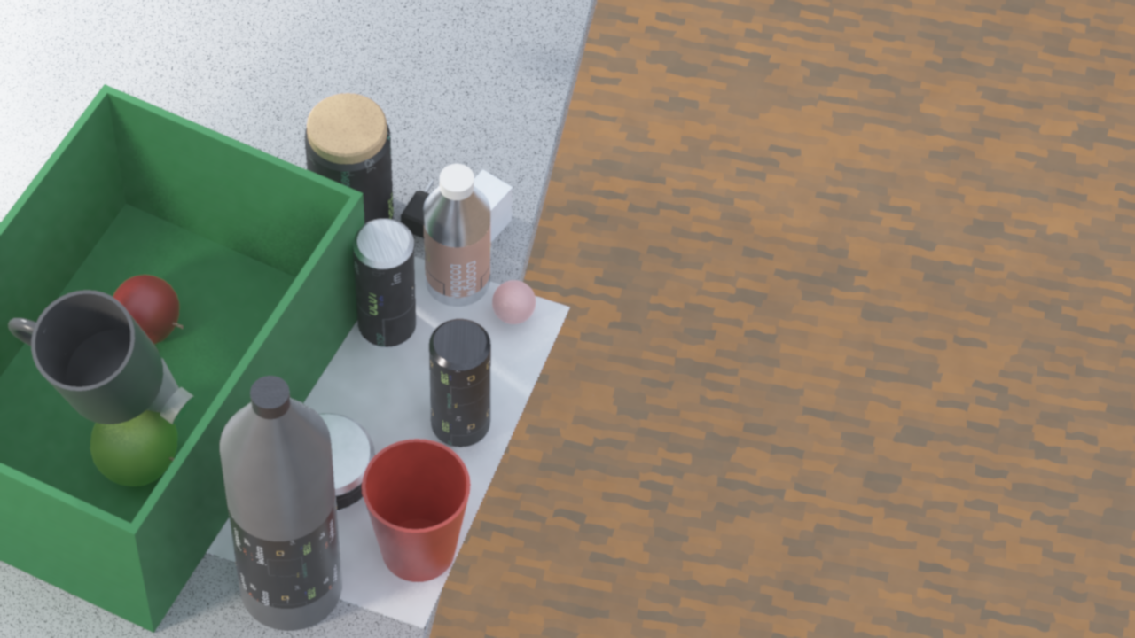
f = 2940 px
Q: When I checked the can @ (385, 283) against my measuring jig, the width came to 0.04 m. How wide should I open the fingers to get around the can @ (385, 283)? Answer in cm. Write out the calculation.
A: True size = 4.0 cm, as given
Answer: 4.0 cm
